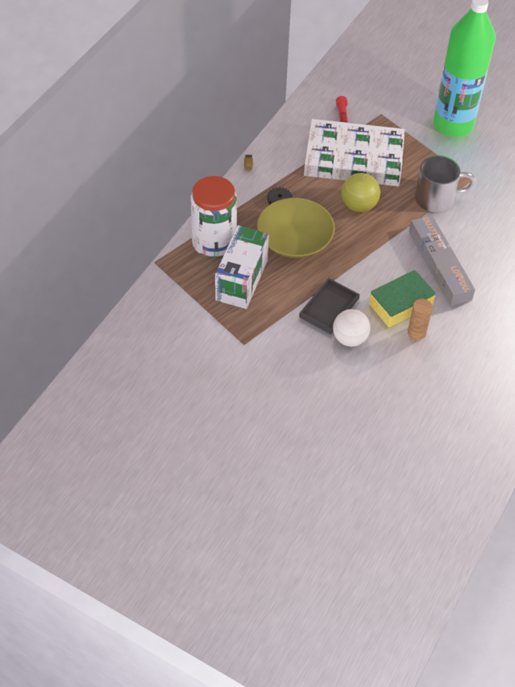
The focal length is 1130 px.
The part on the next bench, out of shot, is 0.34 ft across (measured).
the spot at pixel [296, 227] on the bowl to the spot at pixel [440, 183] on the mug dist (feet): 1
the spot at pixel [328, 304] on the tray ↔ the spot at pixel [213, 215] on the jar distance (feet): 0.9
